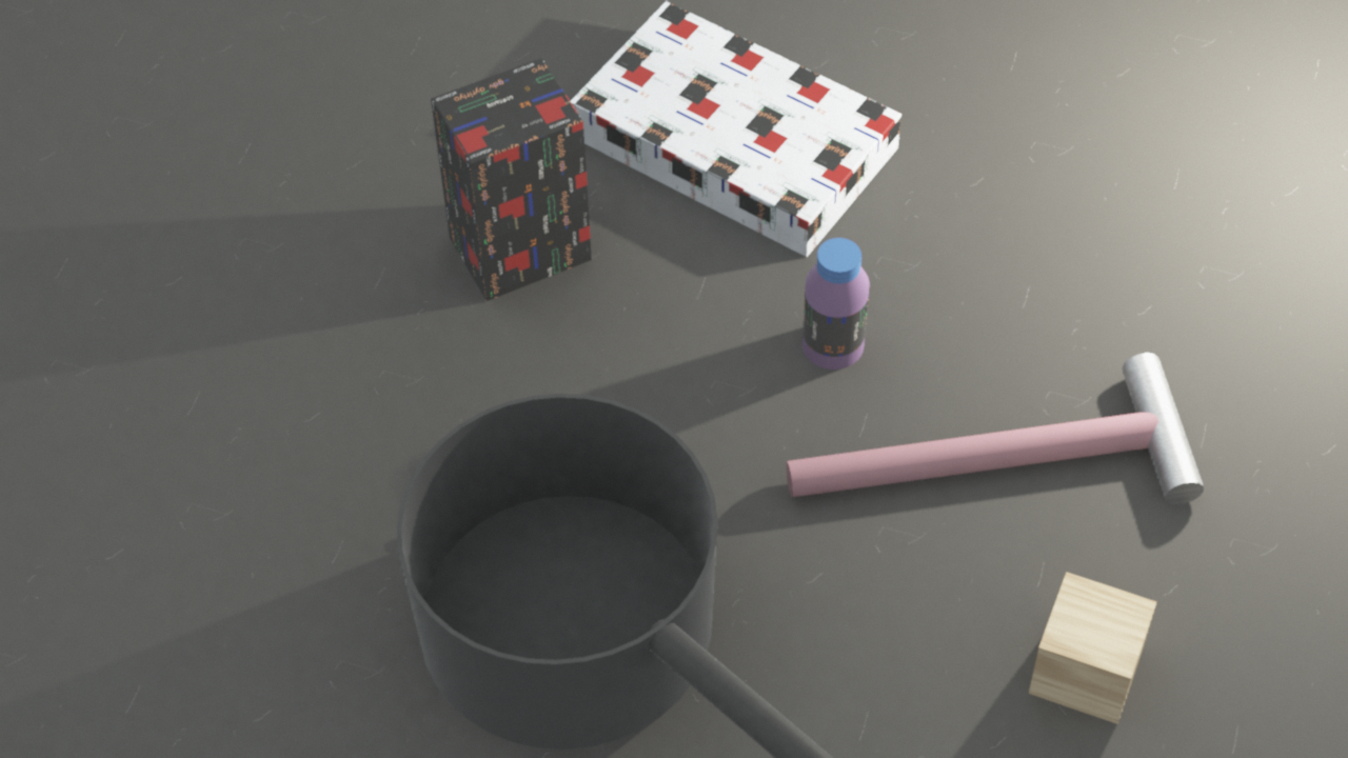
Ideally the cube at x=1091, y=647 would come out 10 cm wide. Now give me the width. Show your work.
Distance from the camera ≈ 148.4 cm
Edge pixels: (1045, 632), (1137, 662)
Apparent span = √((1137 − 1045)² + (662 − 632)²) = 97 px
Focal length ≈ 2370 px
True span = distance from the camera × apparent span ÷ focal length = 148.4 × 97 ÷ 2370 = 6.1 cm
